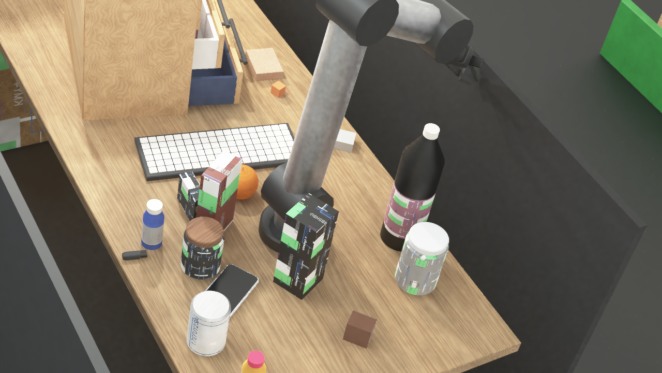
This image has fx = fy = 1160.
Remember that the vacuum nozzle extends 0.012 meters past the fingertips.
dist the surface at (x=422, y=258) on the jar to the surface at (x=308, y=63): 1.09 meters
